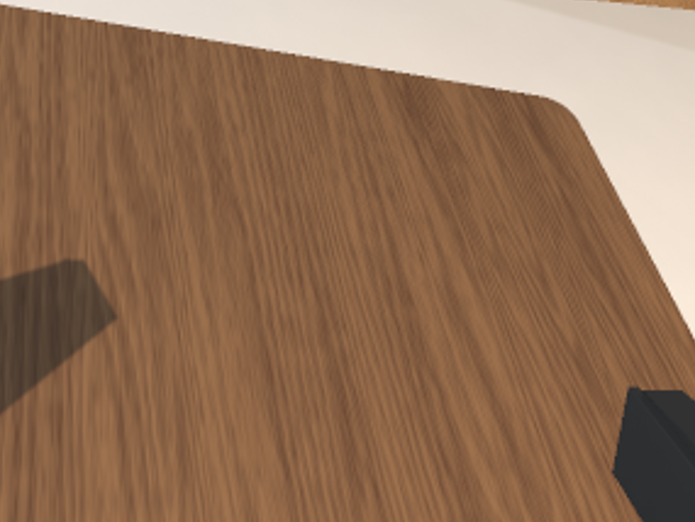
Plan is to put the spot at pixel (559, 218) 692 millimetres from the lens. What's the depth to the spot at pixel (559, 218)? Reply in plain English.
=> 376 millimetres.
